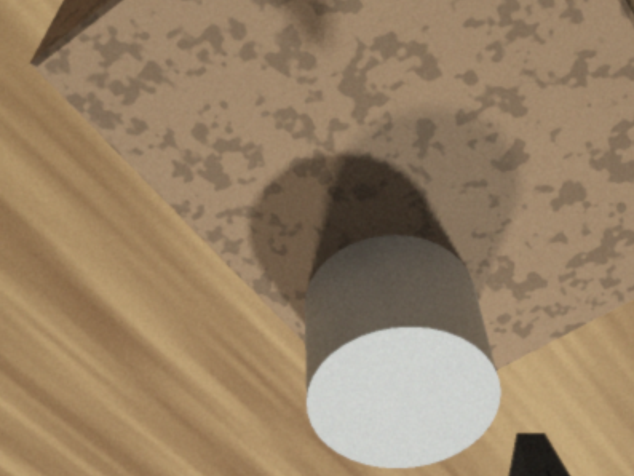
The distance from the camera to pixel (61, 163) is 177 millimetres.
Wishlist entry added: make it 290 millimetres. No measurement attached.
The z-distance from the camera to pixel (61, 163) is 177 millimetres.
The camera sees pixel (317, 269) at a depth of 143 millimetres.
